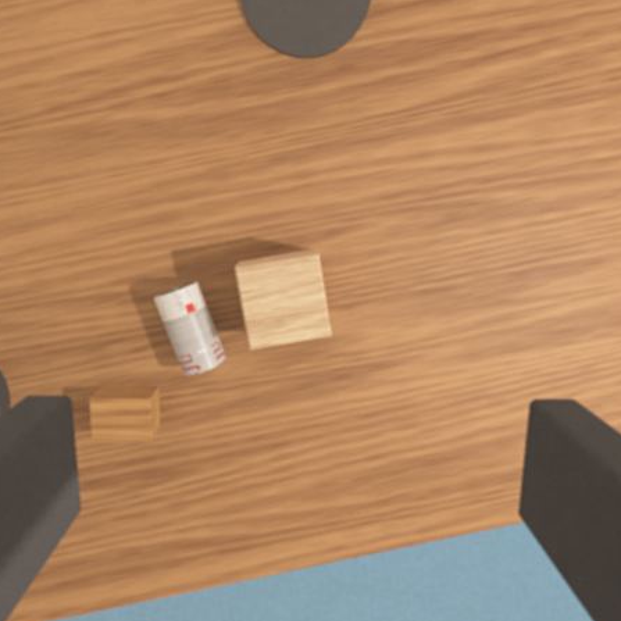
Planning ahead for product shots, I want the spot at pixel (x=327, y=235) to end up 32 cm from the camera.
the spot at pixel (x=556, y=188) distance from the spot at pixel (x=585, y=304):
10 cm
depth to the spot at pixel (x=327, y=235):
39 cm
